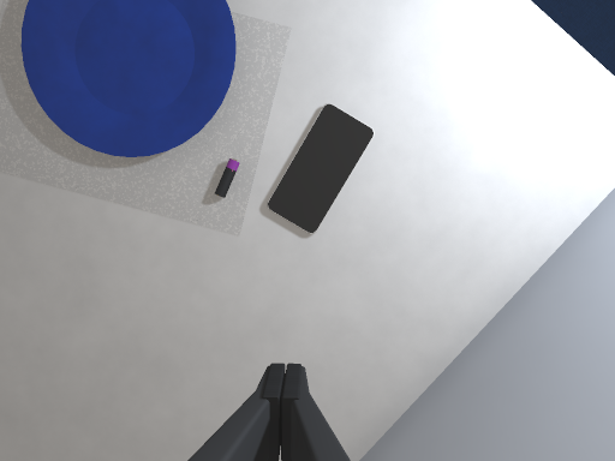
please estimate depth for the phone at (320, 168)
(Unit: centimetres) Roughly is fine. Approximately 40 cm
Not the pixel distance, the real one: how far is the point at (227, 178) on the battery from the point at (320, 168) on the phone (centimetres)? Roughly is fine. Approximately 12 cm
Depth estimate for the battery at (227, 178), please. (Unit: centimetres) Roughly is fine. Approximately 40 cm
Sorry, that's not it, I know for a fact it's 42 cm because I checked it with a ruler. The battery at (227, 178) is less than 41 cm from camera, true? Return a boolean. False
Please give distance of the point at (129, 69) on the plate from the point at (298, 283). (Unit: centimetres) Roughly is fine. Approximately 37 cm
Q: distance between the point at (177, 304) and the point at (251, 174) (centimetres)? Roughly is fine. Approximately 21 cm
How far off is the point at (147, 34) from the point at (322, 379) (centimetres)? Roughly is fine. Approximately 54 cm
